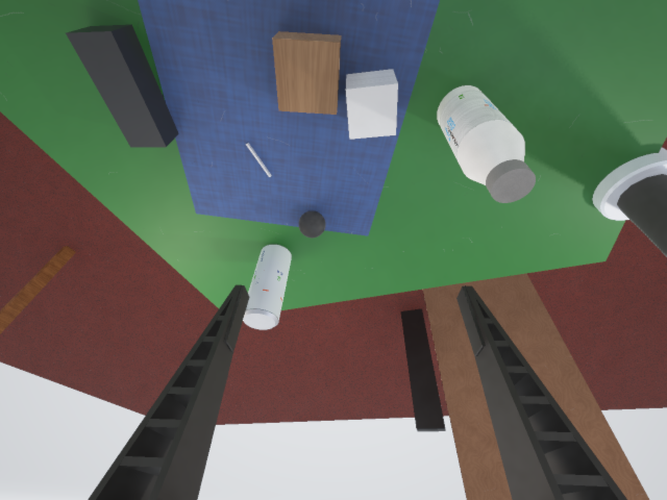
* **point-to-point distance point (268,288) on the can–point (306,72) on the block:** 276 mm
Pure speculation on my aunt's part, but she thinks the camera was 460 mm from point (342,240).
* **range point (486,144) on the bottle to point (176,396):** 256 mm
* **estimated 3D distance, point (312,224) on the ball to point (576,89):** 328 mm
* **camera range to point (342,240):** 470 mm
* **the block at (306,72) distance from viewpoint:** 269 mm
